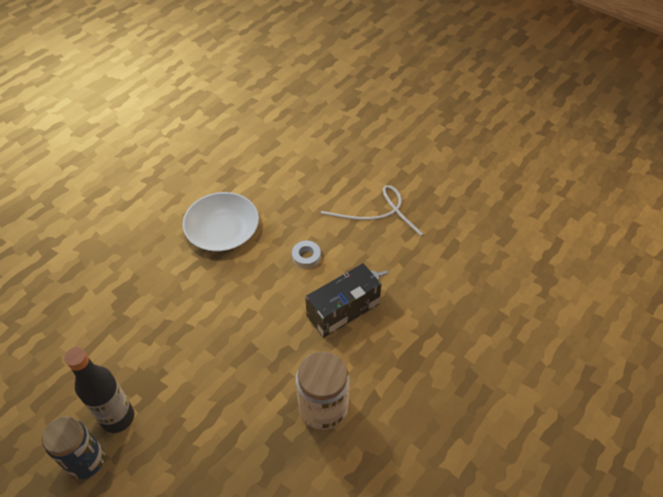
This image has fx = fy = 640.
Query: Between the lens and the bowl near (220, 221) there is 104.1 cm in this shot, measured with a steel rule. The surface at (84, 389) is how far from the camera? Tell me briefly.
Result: 73.9 cm.
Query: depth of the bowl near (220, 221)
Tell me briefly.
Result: Based on your figure, 104.1 cm.
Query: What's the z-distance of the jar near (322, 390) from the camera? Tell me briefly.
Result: That's 75.8 cm.
